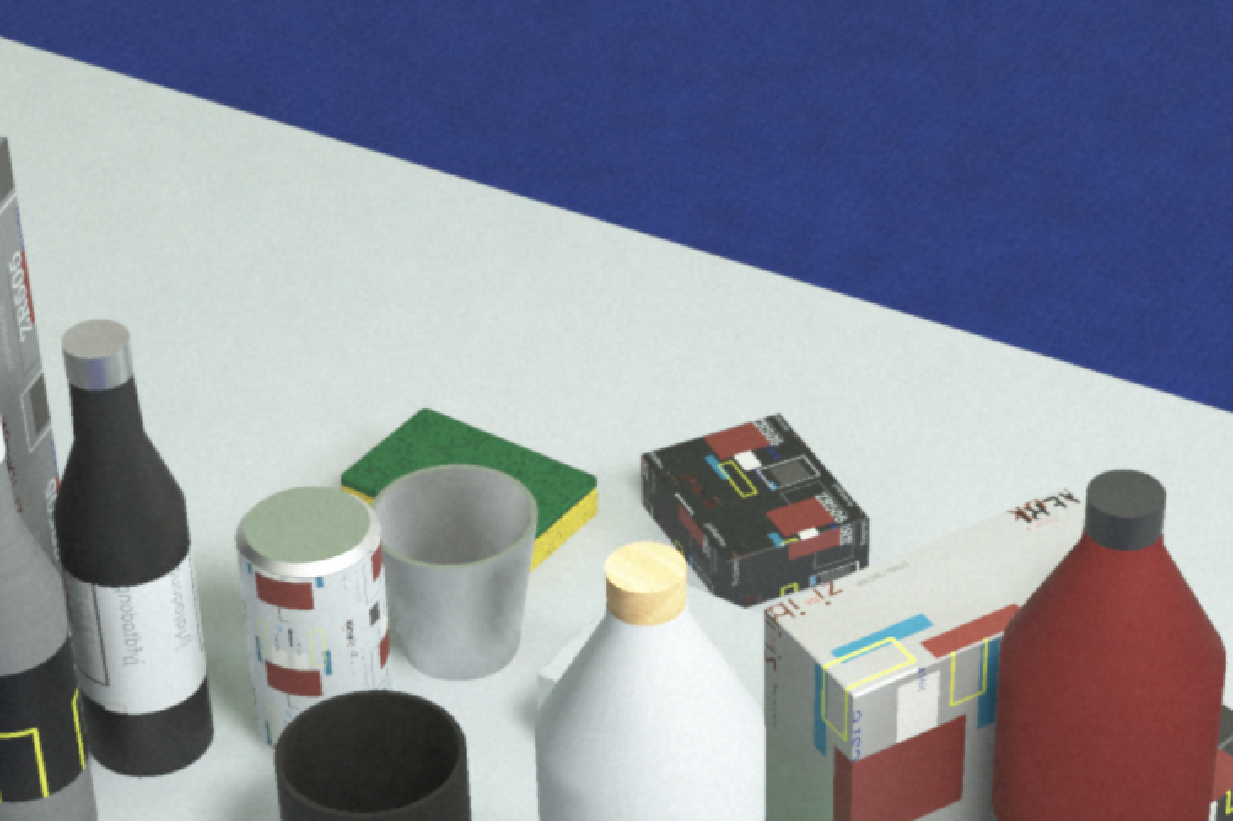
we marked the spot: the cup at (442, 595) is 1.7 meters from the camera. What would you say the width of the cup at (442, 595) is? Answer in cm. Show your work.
Depth = 170.0 cm (as stated)
Opposite edges: (384, 585), (529, 560)
Size in pixels = √((529 − 384)² + (585 − 560)²) = 147 px
Focal length ≈ 3670 px
True size = depth × size in pixels ÷ focal length = 170.0 × 147 ÷ 3670 = 6.8 cm
